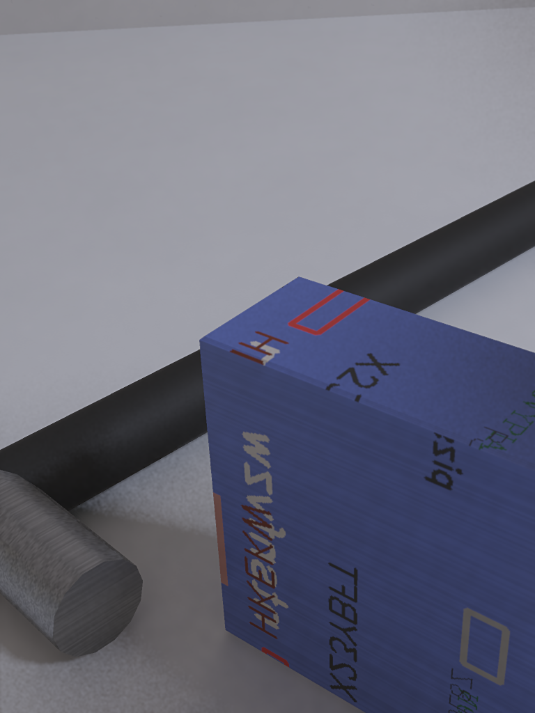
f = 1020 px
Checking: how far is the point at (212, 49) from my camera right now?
Close to 73.4 centimeters.
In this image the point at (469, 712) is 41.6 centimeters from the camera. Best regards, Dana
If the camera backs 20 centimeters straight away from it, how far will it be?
Going by the figure you gave, it's 61.6 centimeters.
